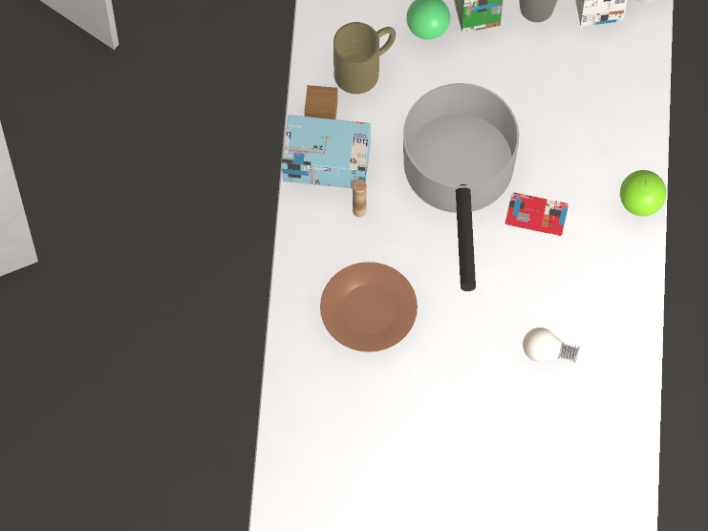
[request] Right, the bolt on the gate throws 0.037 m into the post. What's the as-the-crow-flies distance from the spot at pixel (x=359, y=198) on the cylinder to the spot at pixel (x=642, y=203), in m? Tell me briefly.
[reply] About 0.41 metres apart.
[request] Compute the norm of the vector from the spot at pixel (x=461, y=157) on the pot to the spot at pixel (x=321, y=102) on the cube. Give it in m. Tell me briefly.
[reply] Around 0.22 metres.
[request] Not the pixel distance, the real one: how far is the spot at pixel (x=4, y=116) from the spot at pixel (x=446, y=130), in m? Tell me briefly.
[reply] Just about 1.05 metres.
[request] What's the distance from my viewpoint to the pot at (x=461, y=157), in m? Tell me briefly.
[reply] Estimated at 4.16 metres.
